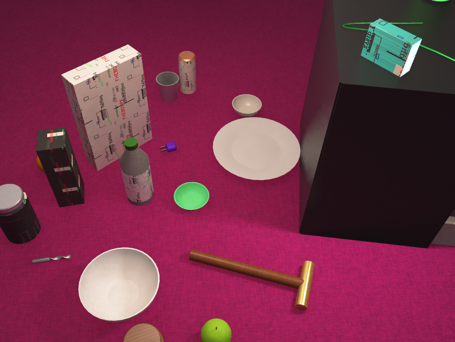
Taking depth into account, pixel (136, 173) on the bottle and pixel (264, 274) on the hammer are 37.6 cm apart.
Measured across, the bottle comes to 6.8 cm.
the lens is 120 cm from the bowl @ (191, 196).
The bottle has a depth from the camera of 108.4 cm.
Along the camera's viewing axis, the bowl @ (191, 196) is 120 cm out.
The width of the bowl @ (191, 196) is 9.3 cm.
